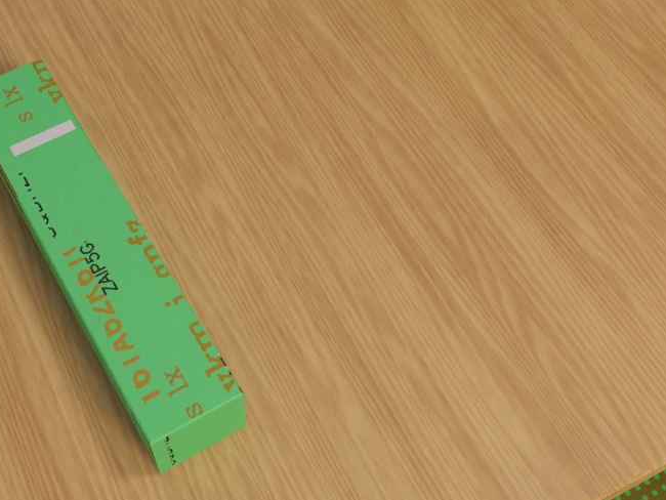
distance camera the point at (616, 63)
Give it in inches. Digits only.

20.1

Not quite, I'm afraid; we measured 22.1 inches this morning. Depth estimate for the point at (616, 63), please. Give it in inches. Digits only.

22.1

